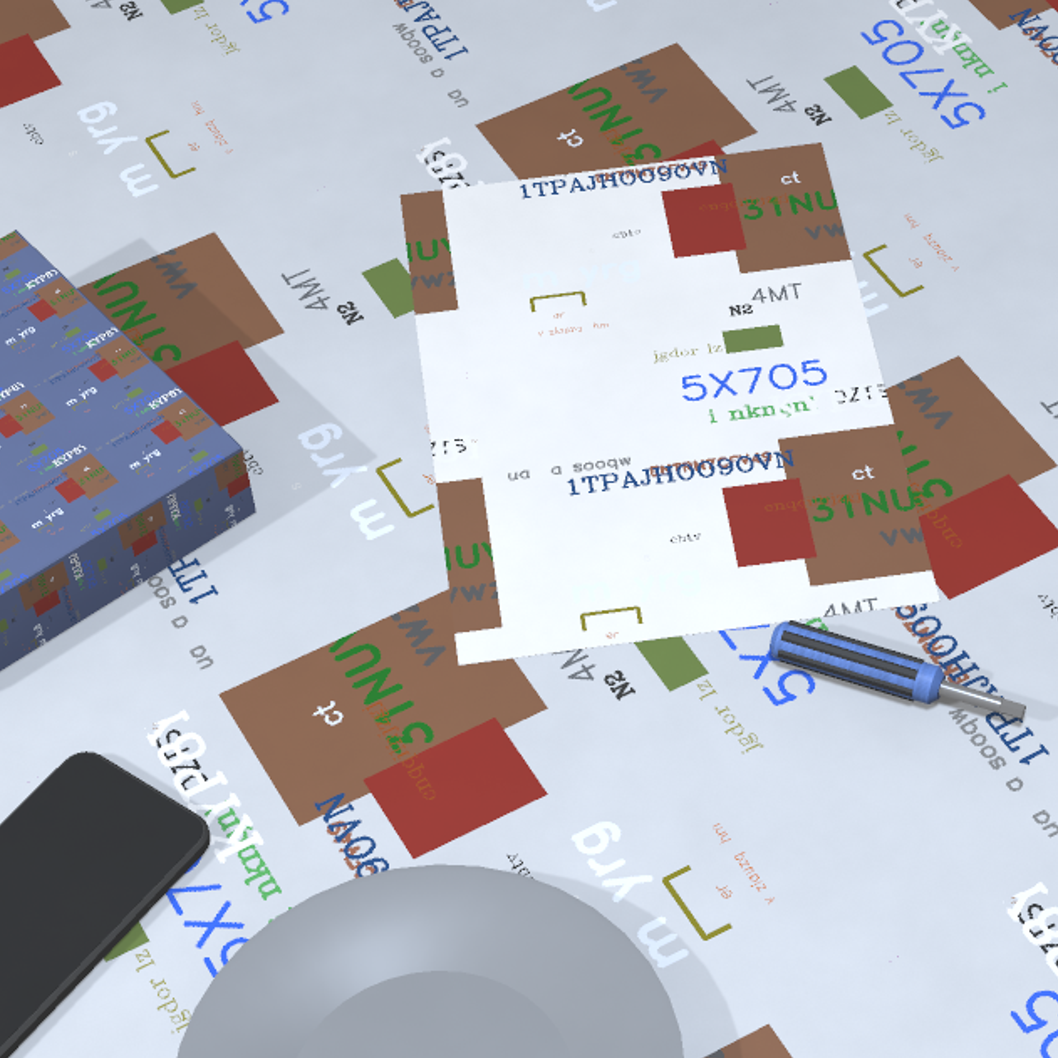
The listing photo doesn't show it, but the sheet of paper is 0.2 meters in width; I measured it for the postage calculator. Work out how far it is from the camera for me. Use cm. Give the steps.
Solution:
Real span ≈ 20.0 cm, as given
Endpoints: (429, 430), (879, 370)
Span in pixels = √((879 - 429)² + (430 - 370)²) = 454 px
Focal length ≈ 3000 px
Depth = focal length × real span / span in pixels = 3000 × 20.0 / 454 = 132.2 cm
